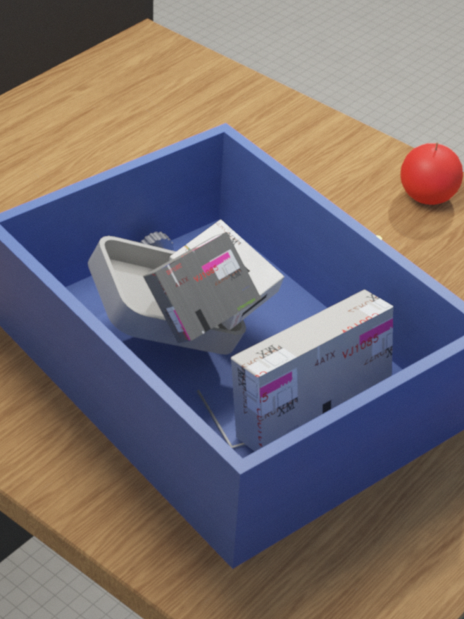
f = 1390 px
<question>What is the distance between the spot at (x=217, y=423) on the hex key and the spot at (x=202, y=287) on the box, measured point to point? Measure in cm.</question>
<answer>Approximately 13.4 centimeters</answer>
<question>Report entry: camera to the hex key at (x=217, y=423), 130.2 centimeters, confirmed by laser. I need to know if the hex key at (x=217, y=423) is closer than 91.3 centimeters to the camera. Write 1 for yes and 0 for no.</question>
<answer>0</answer>
